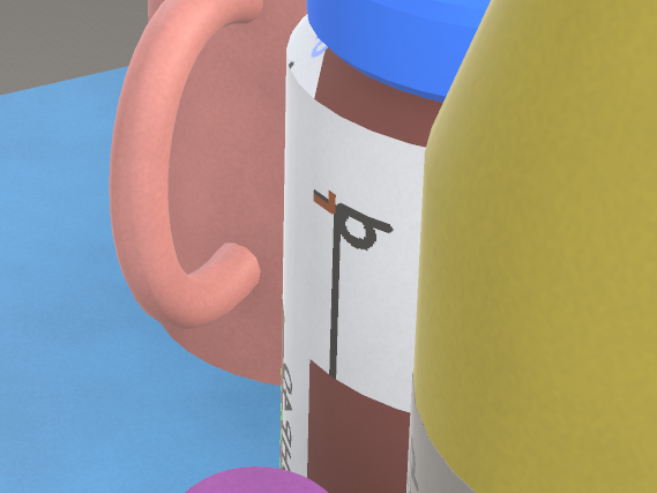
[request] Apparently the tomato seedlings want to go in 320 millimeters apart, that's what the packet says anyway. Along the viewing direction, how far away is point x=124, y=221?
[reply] Looks like 355 millimeters.
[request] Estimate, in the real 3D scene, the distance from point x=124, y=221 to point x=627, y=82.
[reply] The distance is about 204 millimeters.
